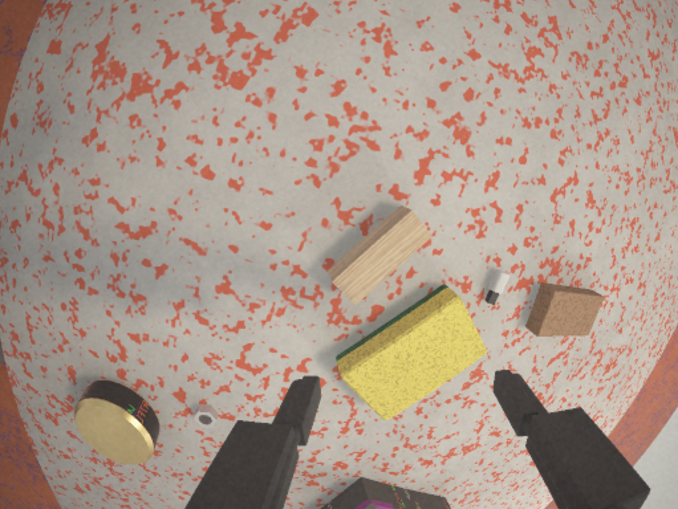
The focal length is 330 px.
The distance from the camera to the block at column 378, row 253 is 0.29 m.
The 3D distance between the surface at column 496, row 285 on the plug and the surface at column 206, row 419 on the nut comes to 0.381 m.
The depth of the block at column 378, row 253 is 0.29 m.
